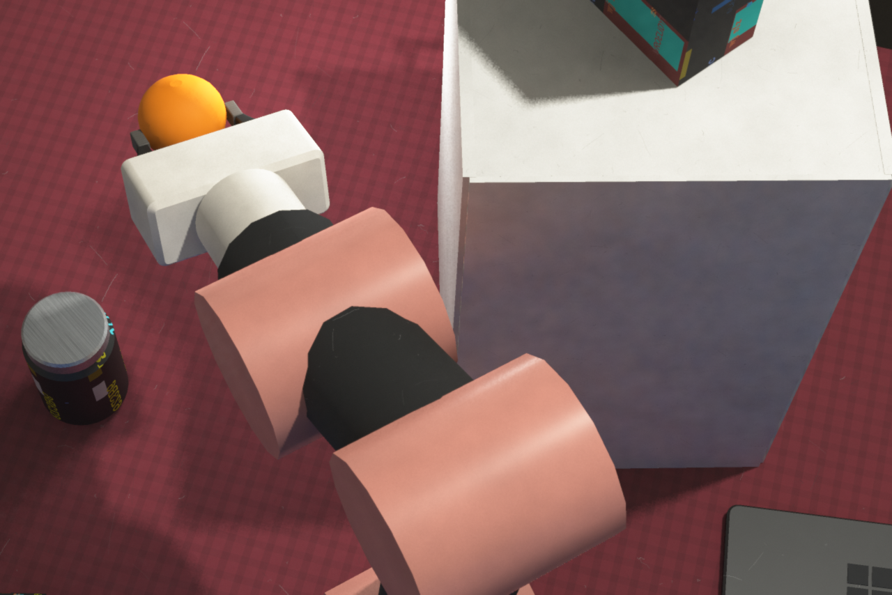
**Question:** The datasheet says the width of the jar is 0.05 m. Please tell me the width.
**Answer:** 0.05 m

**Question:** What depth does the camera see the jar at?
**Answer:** 0.97 m

